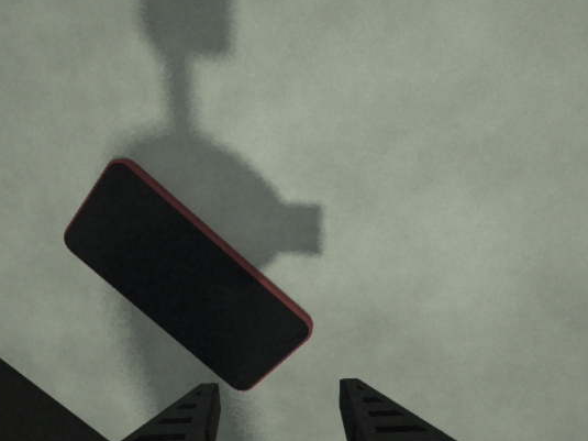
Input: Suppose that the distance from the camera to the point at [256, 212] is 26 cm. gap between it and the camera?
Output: Relative to the camera, the point at [256, 212] sits at a depth of 26 cm.
